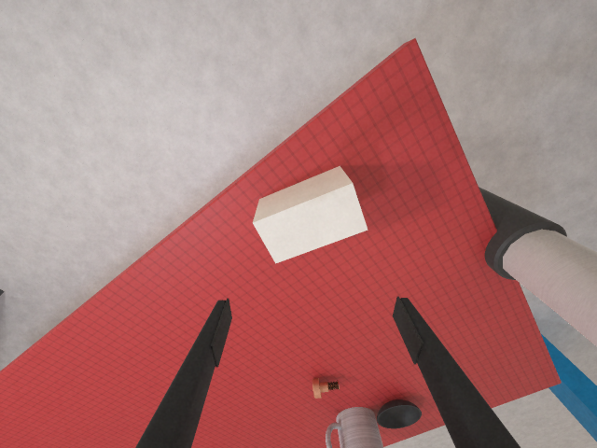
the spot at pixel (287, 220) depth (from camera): 0.235 metres
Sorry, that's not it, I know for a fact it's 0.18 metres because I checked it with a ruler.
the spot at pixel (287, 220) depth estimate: 0.18 metres
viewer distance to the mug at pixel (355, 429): 0.363 metres
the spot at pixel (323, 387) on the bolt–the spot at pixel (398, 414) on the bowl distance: 0.165 metres
